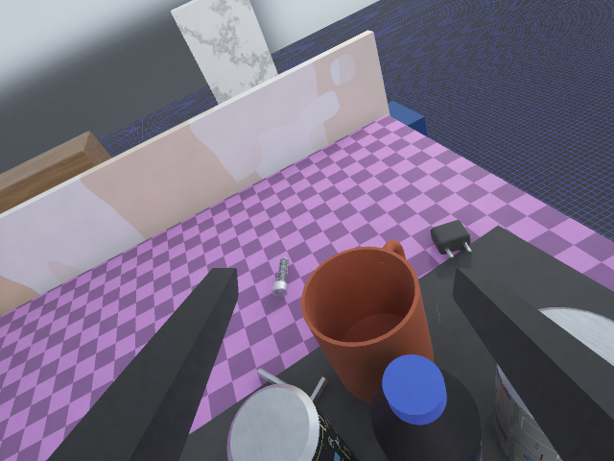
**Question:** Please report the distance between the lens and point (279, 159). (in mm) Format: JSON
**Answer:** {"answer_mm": 655}

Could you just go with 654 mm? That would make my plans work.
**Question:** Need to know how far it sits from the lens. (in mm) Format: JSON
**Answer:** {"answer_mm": 655}

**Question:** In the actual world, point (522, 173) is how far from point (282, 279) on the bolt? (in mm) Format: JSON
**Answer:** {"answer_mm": 1524}

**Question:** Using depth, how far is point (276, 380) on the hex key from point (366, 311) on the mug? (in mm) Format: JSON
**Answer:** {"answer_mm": 111}

